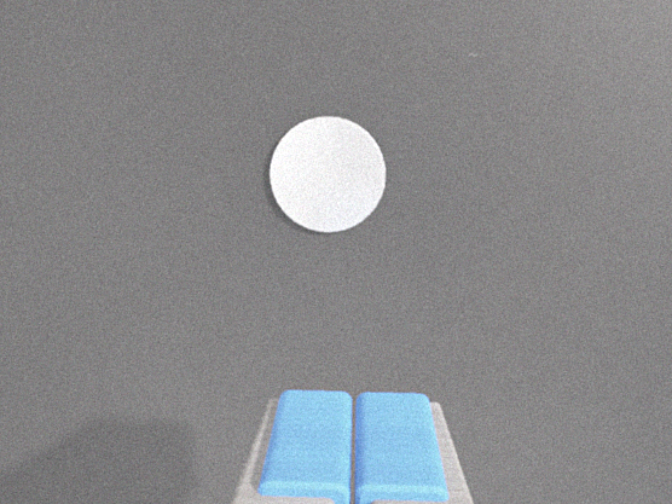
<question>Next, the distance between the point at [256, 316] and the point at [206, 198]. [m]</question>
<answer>0.027 m or so.</answer>
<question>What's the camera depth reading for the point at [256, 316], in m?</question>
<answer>It's 0.14 m away.</answer>
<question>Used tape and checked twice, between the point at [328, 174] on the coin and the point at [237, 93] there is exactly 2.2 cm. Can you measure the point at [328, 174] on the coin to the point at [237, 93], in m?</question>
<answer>0.022 m, as you mentioned.</answer>
